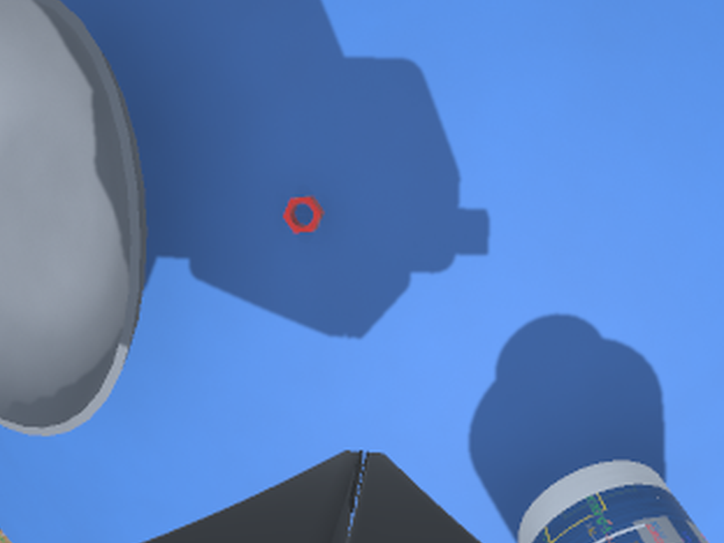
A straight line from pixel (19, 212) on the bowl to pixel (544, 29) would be 19.1 cm long.
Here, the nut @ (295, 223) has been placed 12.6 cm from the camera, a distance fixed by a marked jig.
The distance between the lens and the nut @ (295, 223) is 12.6 cm.
